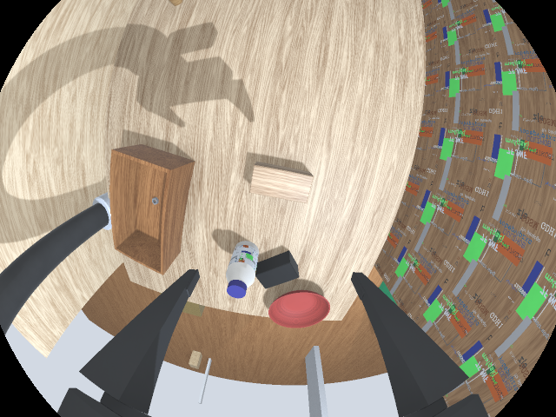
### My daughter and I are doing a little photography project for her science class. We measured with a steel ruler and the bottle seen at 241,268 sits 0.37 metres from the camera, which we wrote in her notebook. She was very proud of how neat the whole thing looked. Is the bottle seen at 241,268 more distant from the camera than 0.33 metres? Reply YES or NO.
YES.

